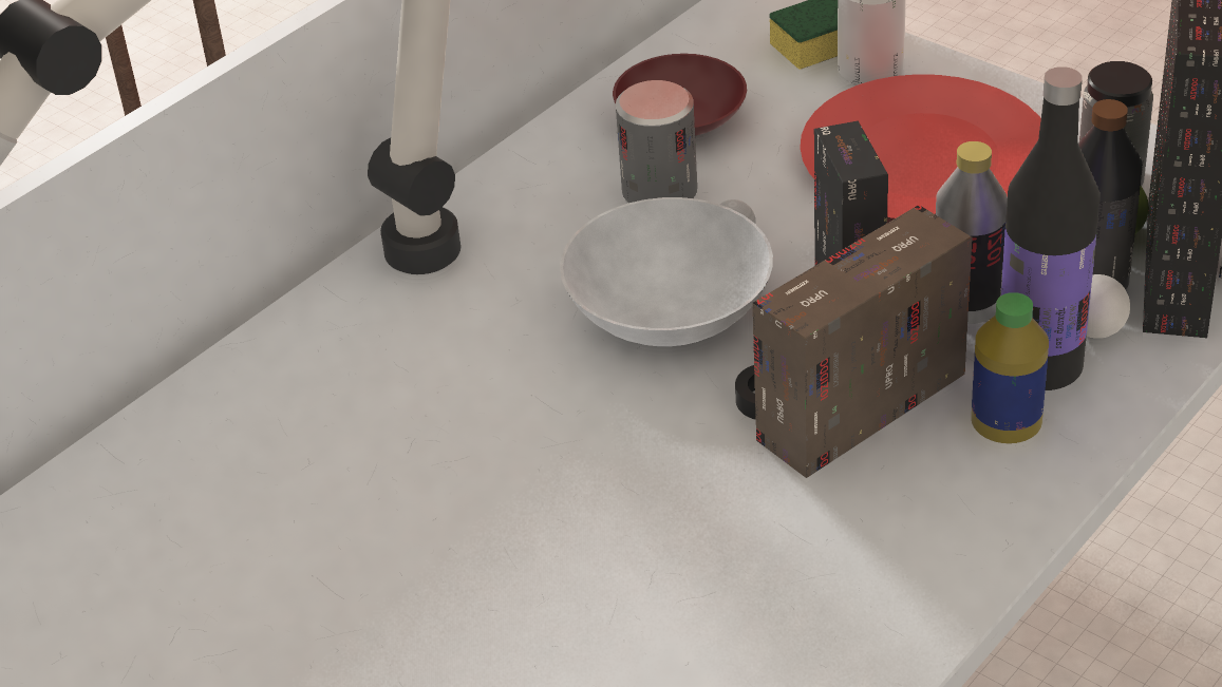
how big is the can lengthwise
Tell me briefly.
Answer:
The overall length of the can works out to 11cm.
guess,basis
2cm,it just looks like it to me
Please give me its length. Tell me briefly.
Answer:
The longest visible dimension of the can is 11cm.
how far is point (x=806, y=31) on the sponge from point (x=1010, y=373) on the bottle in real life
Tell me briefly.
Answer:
The straight-line distance between point (x=1010, y=373) on the bottle and point (x=806, y=31) on the sponge is 61cm.
